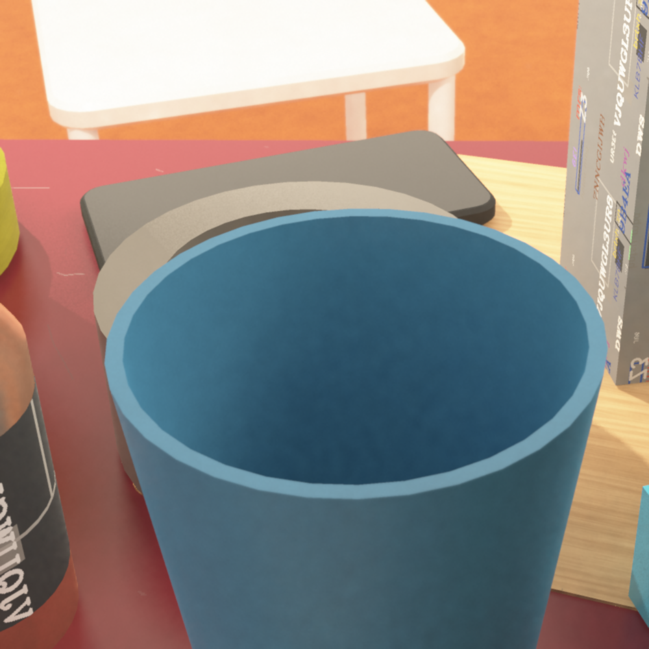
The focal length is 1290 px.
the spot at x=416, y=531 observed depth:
19.1 cm
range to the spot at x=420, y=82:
134.7 cm
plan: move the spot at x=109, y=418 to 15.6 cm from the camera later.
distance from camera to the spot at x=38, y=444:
29.1 cm
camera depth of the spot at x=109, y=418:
38.7 cm
